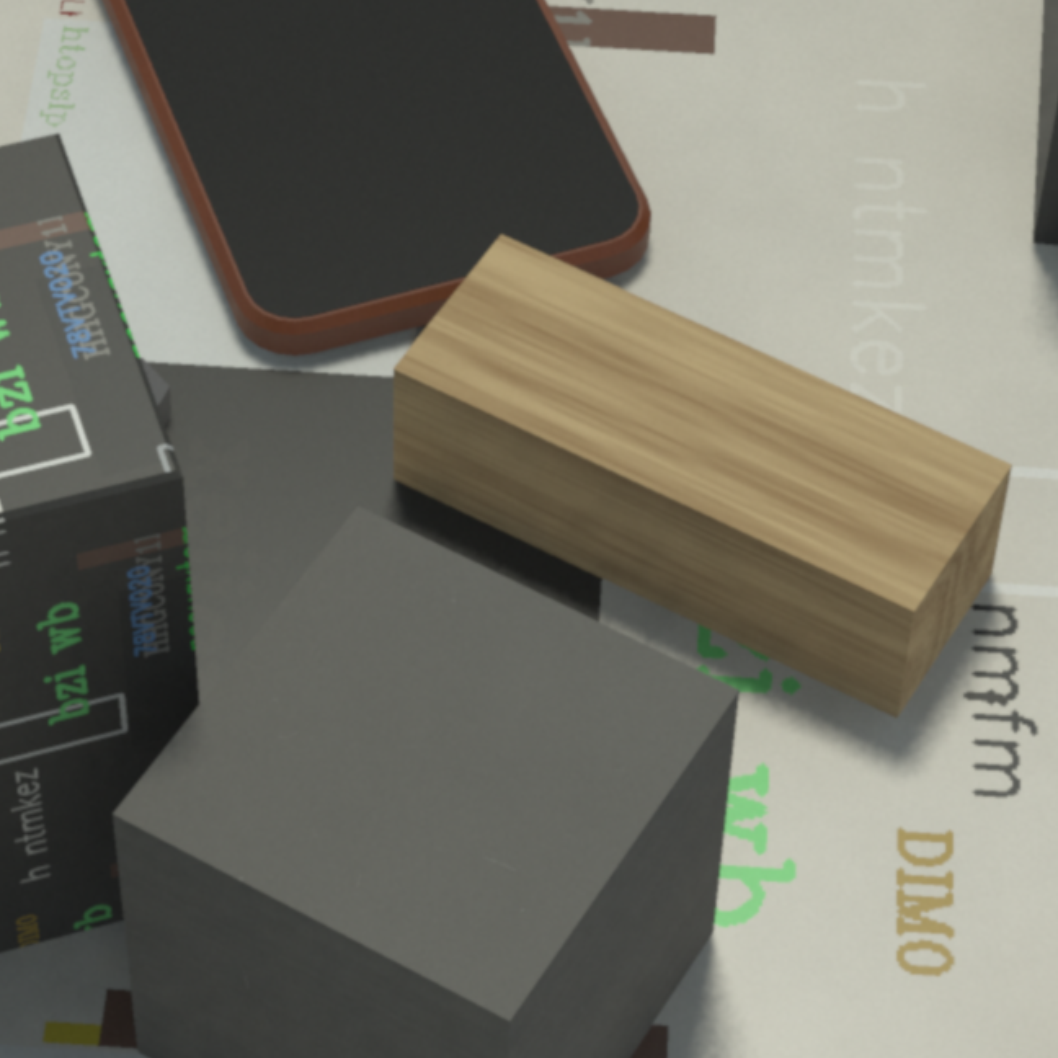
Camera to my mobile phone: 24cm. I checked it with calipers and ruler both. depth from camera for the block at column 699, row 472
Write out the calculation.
True span ≈ 9.1 cm
Edges: (418, 336), (972, 600)
Span in the image = √((972 - 418)² + (600 - 336)²) = 614 px
Focal length ≈ 4040 px
Distance = focal length × true span / span in the image = 4040 × 9.1 / 614 = 59.9 cm
